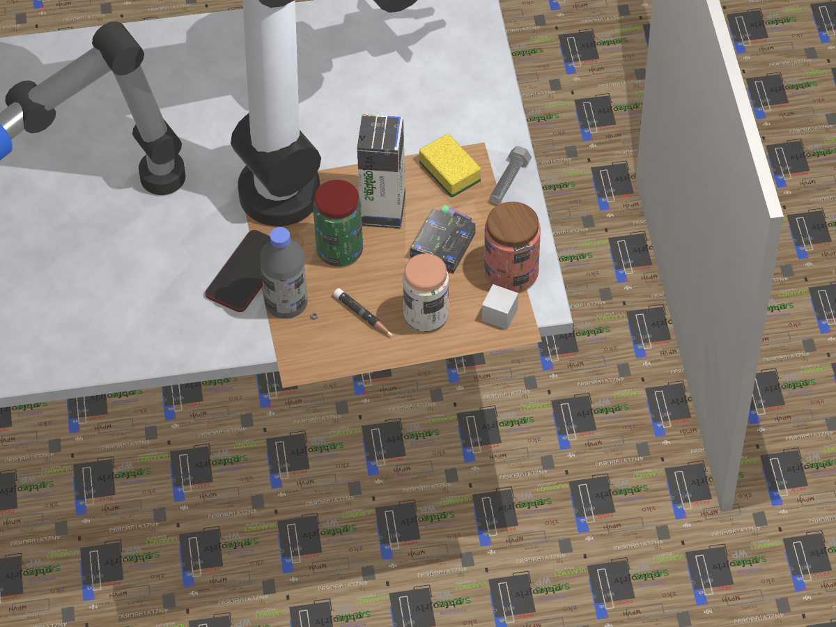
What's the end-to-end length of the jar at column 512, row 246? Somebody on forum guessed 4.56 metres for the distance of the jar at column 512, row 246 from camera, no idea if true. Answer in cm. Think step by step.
Distance ≈ 384.9 cm
Endpoints: (510, 289), (514, 201)
Apparent size = √((514 − 510)² + (289 − 201)²) = 88 px
Focal length ≈ 2500 px
True size = distance × apparent size ÷ focal length = 384.9 × 88 ÷ 2500 = 13.5 cm
